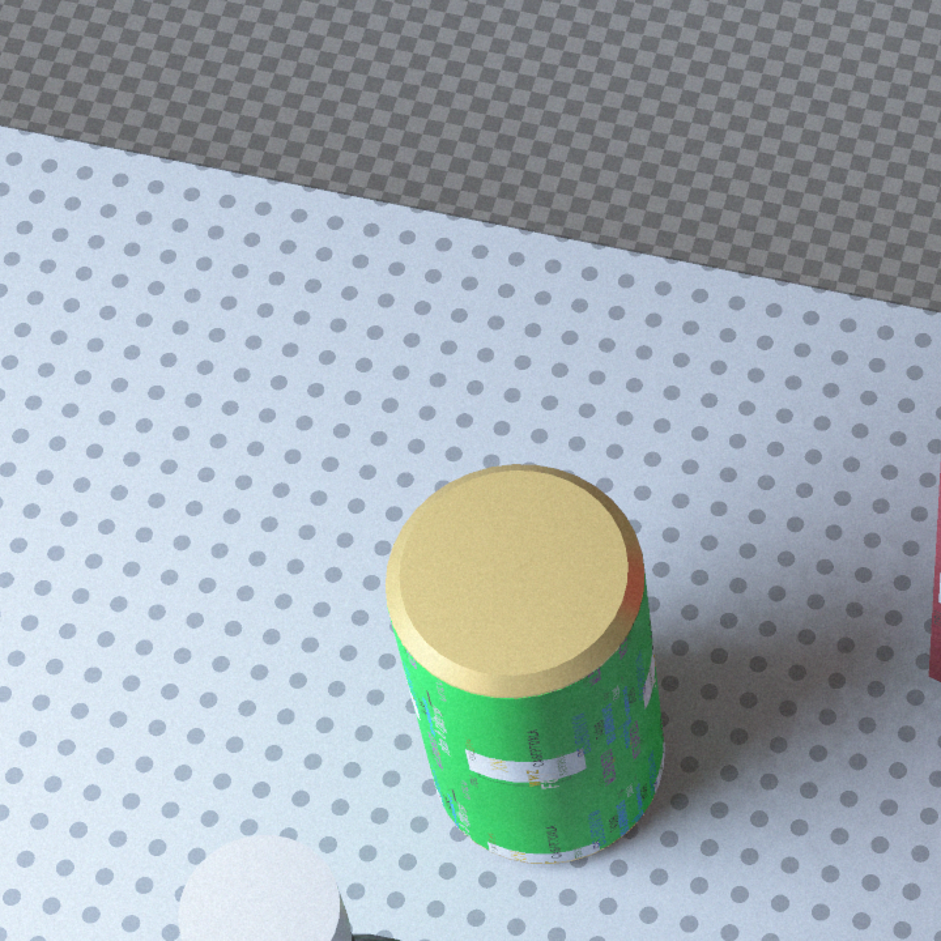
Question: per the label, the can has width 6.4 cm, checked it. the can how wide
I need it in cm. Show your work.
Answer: Real span = 6.4 cm (as stated)
Answer: 6.4 cm
